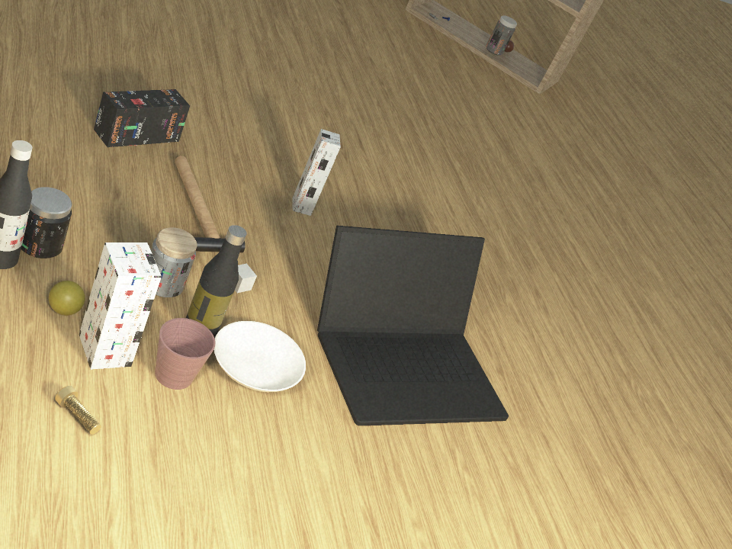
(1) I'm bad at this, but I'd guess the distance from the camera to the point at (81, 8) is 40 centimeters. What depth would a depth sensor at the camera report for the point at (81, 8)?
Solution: 239 centimeters
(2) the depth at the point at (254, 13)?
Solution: 274 centimeters
